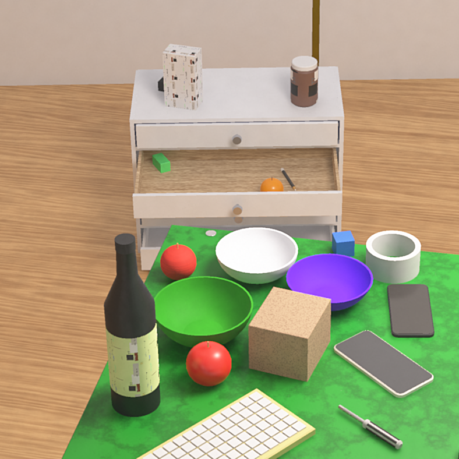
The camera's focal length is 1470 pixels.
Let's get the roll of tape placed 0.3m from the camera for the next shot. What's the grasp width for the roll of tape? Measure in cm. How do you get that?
Distance from the camera ≈ 251.4 cm
Opposite edges: (366, 257), (419, 257)
Size in pixels = 419 - 366 = 53 px
Real size = distance from the camera * size in pixels / focal length = 251.4 * 53 / 1470 = 9.1 cm
